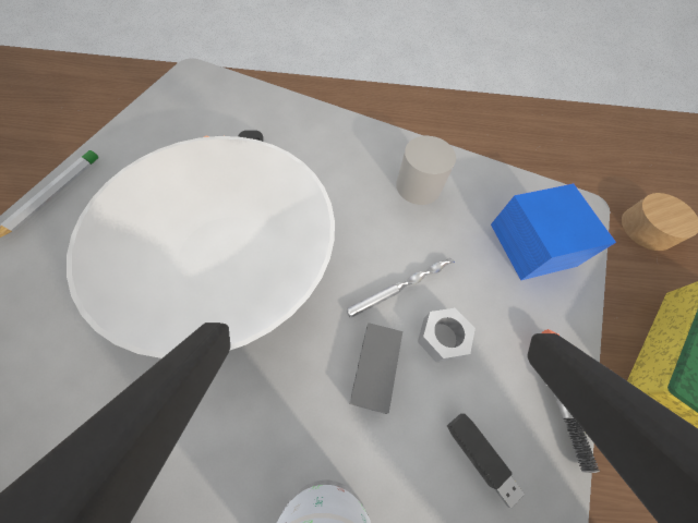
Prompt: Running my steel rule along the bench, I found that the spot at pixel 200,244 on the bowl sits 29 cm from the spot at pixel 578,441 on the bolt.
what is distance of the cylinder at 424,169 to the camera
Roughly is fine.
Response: 25 cm.

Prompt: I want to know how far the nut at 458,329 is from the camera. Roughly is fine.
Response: 22 cm.

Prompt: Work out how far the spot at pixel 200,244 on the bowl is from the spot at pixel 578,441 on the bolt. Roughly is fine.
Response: 29 cm.

